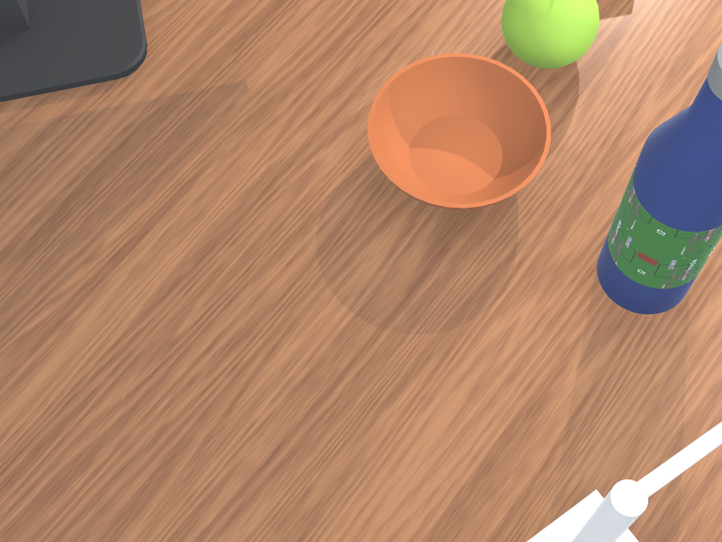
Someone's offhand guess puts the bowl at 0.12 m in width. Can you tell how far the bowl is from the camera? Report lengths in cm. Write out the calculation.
Real size ≈ 12.1 cm
Opposite edges: (368, 131), (550, 131)
Size in pixels = 550 - 368 = 182 px
Focal length ≈ 1080 px
Depth = focal length * real size / size in pixels = 1080 * 12.1 / 182 = 71.8 cm
